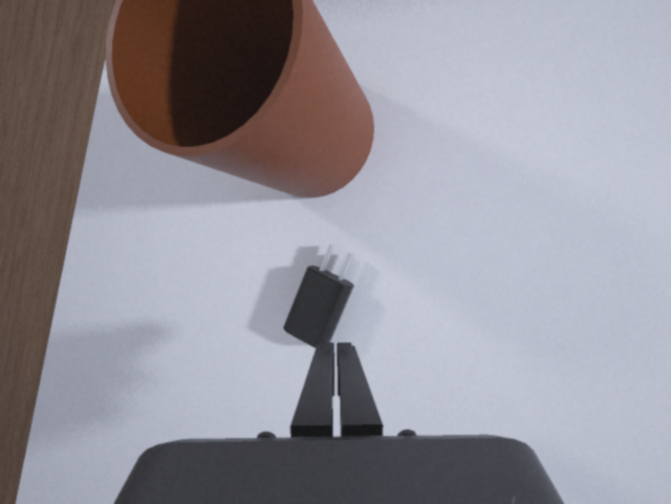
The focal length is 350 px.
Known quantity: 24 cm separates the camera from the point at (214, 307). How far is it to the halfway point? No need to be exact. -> 12 cm.
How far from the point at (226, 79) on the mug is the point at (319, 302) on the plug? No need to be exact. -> Roughly 13 cm.
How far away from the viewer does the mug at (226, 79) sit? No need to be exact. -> Roughly 18 cm.
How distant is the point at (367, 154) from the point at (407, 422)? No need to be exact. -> Roughly 15 cm.
